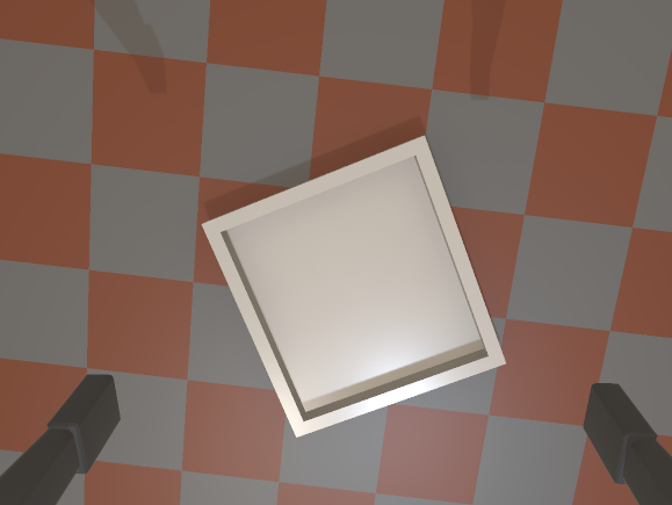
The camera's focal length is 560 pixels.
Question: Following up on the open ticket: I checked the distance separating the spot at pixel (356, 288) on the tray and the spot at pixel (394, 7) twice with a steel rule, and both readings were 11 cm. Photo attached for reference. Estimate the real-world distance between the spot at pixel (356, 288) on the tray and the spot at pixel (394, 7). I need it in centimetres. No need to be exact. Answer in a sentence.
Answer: You said it's 11 cm.

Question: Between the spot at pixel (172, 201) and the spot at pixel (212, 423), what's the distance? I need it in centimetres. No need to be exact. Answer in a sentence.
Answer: It comes to 10 cm.

